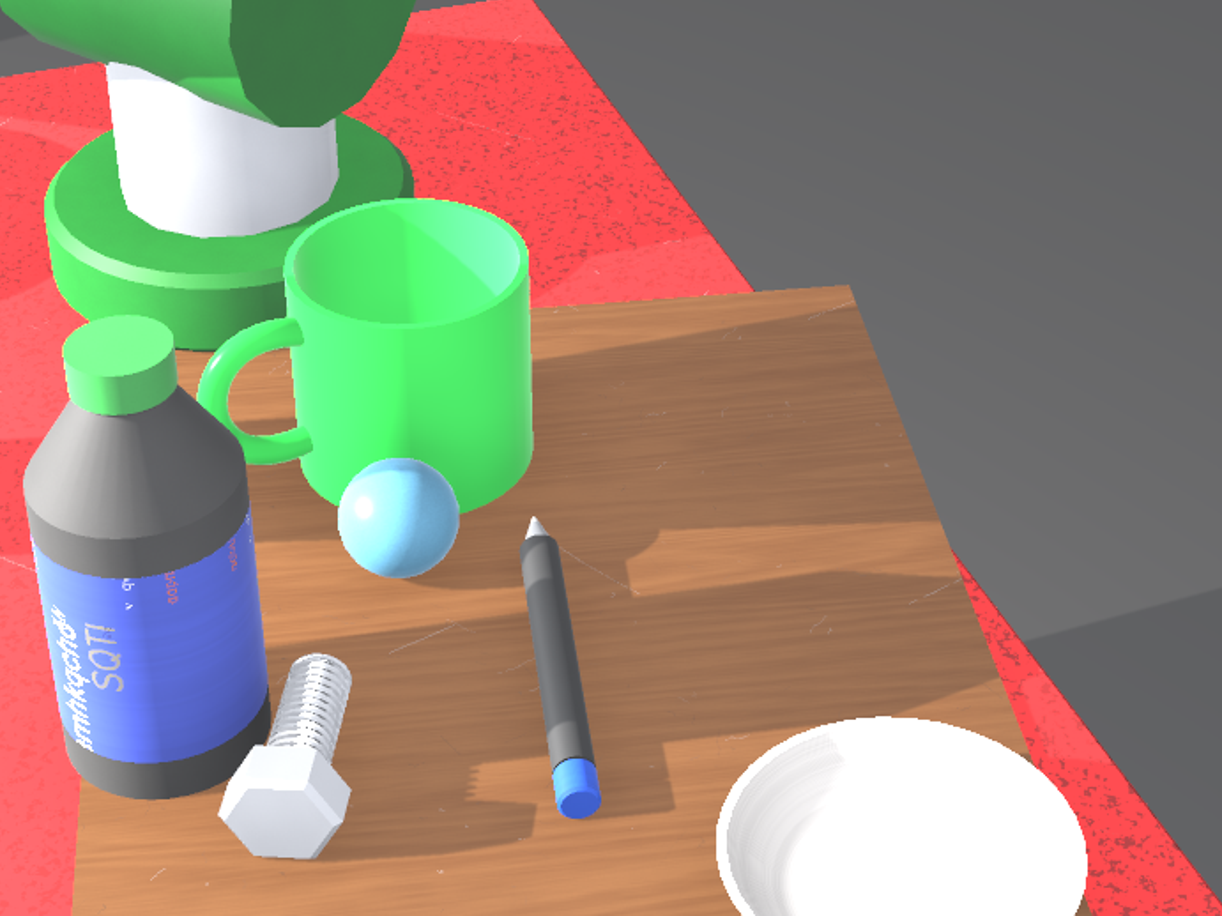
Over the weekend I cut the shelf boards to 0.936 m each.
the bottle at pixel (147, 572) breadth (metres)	0.06
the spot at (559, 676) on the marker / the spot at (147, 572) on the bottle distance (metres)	0.14
